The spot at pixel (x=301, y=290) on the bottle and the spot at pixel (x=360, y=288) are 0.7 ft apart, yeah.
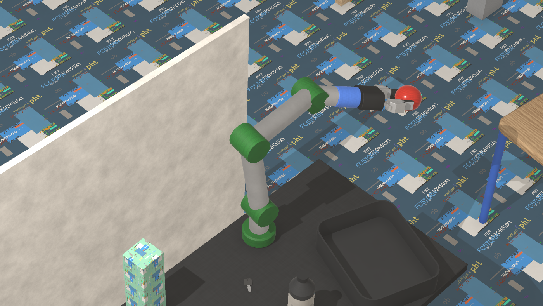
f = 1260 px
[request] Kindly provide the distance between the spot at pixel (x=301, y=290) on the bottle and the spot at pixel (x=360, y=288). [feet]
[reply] I'll go with the given 0.7 ft.
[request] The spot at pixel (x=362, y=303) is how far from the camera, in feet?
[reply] 10 ft from the camera.
